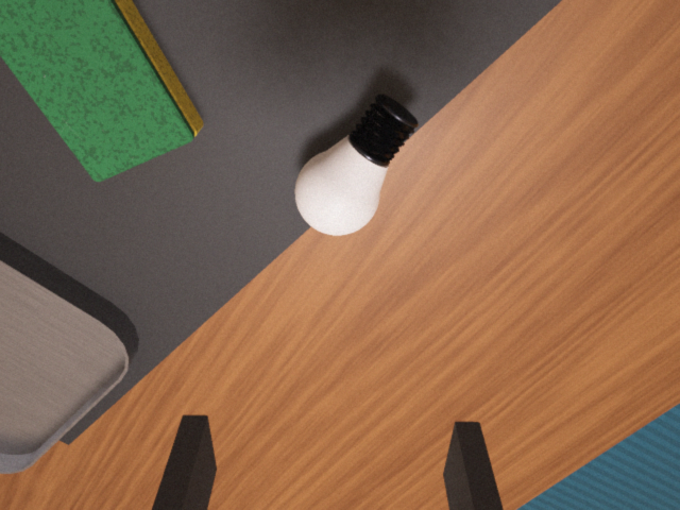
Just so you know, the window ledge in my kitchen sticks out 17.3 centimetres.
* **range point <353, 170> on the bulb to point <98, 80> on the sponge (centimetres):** 13
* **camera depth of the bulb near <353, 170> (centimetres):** 25.1
